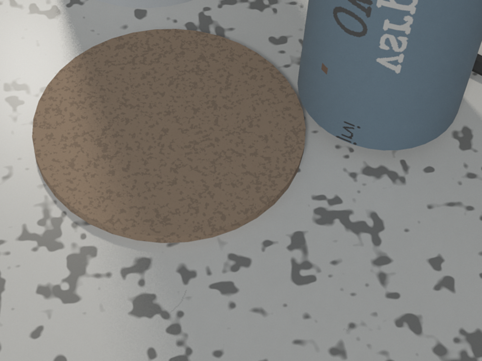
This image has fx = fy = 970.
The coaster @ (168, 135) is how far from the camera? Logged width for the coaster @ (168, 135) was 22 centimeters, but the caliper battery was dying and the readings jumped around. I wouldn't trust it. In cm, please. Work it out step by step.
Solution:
Real span ~ 9.9 cm
Opposite edges: (32, 135), (304, 135)
Apparent span = 304 - 32 = 272 px
Depth = focal length * real span / apparent span = 970 * 9.9 / 272 = 35.3 cm
